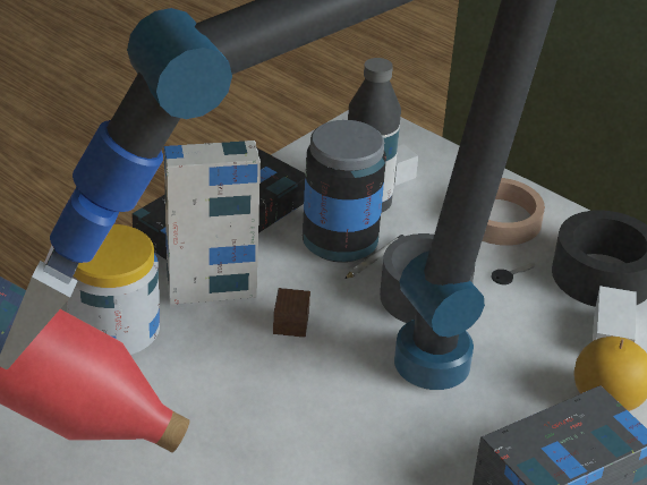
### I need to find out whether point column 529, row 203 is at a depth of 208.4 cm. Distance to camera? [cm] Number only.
150.3

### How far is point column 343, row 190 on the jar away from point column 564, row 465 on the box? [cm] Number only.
37.7

